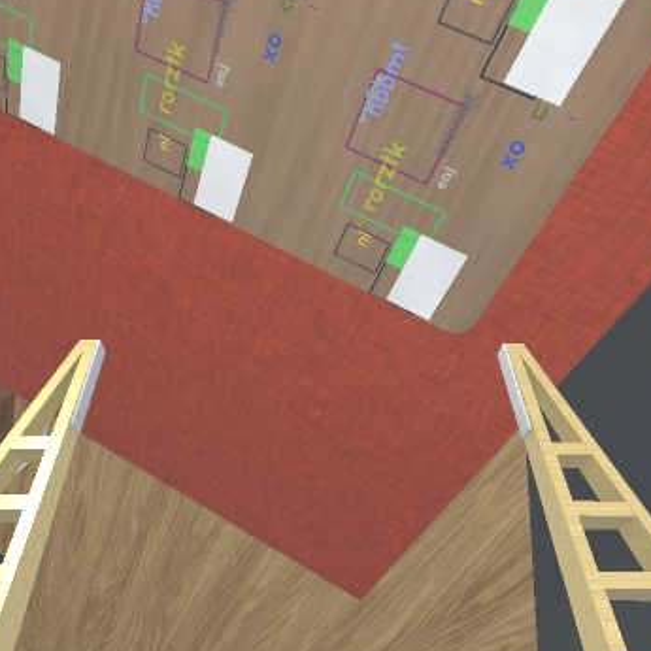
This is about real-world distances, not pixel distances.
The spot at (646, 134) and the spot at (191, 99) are 26 centimetres apart.
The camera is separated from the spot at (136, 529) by 194 centimetres.
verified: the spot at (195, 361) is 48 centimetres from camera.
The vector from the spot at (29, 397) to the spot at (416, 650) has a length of 176 centimetres.
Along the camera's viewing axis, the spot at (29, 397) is 59 centimetres out.
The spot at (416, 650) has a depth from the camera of 191 centimetres.
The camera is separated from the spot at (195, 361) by 48 centimetres.
